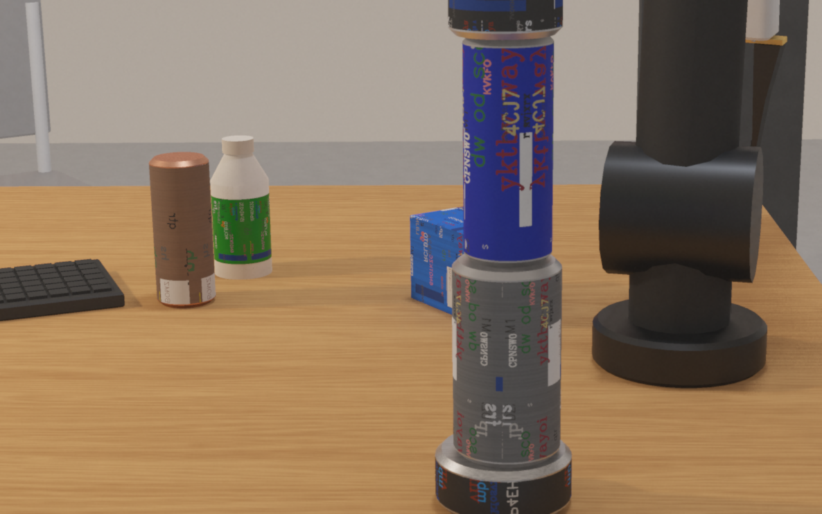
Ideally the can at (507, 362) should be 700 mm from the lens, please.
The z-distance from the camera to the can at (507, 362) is 894 mm.
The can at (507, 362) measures 64 mm across.
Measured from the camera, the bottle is 1440 mm away.
